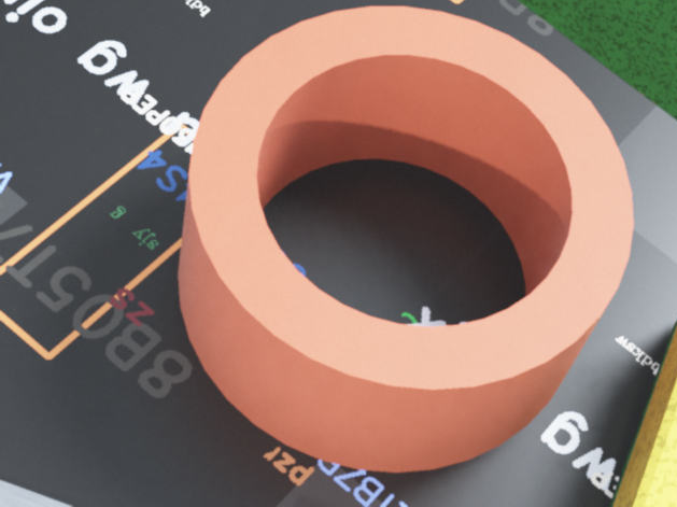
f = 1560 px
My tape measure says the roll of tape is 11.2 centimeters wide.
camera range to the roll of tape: 44.9 centimeters
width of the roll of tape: 11.2 centimeters
